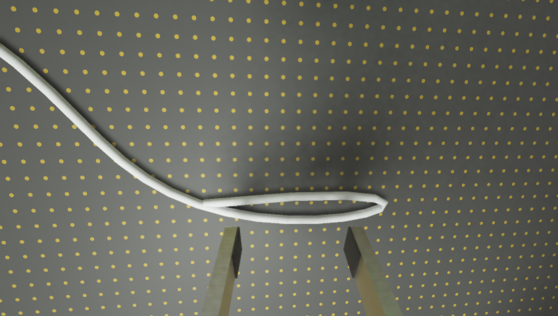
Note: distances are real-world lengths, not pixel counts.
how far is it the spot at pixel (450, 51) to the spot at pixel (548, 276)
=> 0.23 m
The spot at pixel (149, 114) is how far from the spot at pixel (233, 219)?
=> 0.09 m
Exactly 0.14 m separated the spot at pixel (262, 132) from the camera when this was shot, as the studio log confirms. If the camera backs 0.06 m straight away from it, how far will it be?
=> 0.2 m
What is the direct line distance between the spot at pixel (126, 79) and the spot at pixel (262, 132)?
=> 0.09 m
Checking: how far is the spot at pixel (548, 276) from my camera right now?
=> 0.18 m
